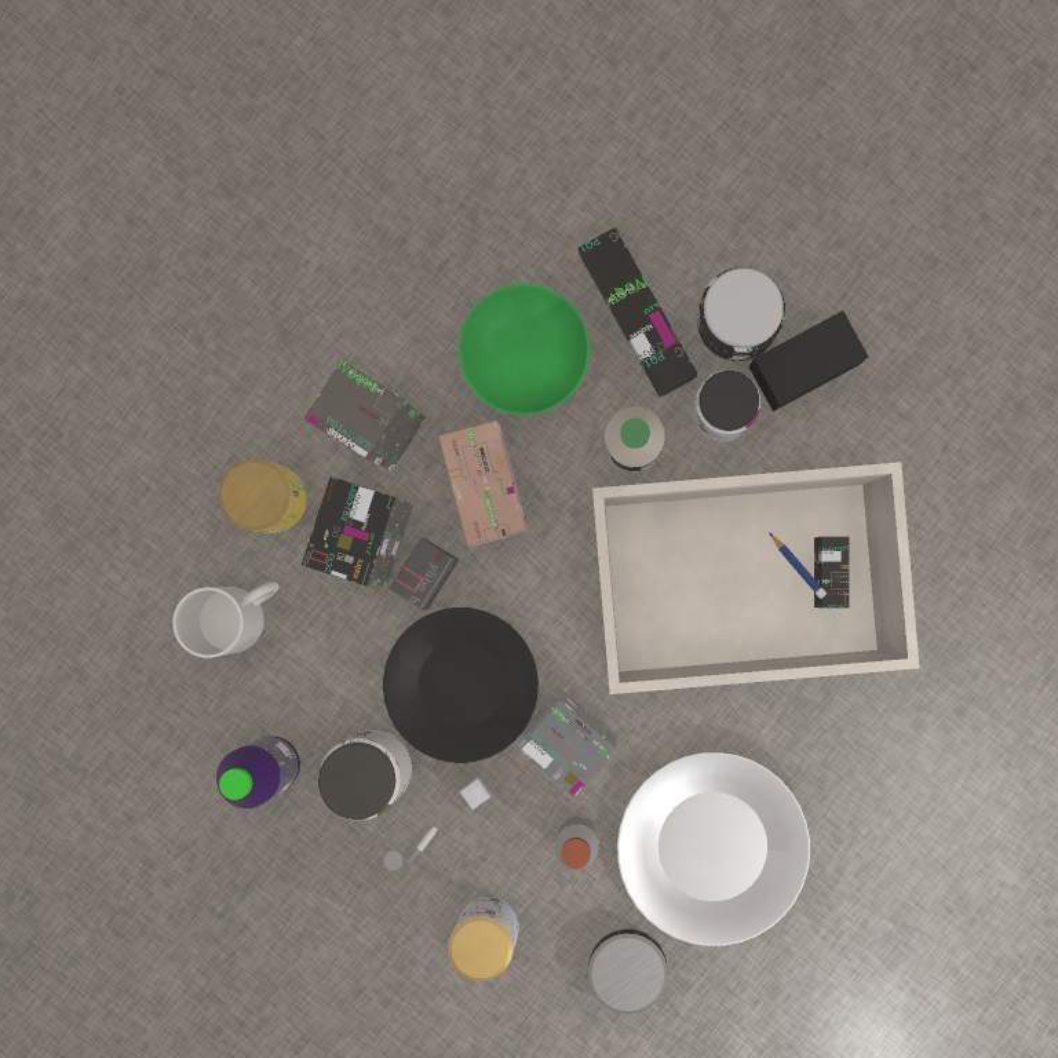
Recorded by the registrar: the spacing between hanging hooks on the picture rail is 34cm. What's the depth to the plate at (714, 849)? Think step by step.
Physical span ≈ 20.4 cm
Edges: (645, 781), (781, 916)
Span in pixels = √((781 - 645)² + (916 - 781)²) = 192 px
Focal length ≈ 1860 px
Distance from the camera = focal length × physical span / span in pixels = 1860 × 20.4 / 192 = 197.6 cm
